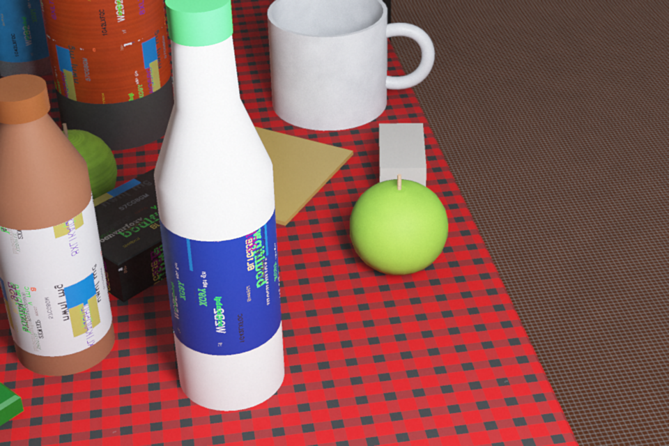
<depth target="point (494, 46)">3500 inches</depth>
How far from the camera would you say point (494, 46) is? I think there's been a mix-up: it looks like 115.7 inches, not 3500 inches.
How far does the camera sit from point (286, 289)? 29.2 inches
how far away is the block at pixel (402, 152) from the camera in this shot 32 inches
